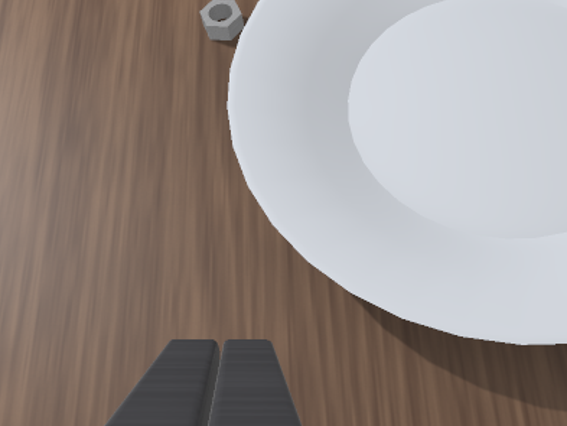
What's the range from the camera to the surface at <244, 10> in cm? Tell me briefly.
32 centimetres, roughly.
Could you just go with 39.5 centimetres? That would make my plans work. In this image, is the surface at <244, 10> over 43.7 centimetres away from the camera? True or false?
False
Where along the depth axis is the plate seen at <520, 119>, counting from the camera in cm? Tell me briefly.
26.9 centimetres from the camera.
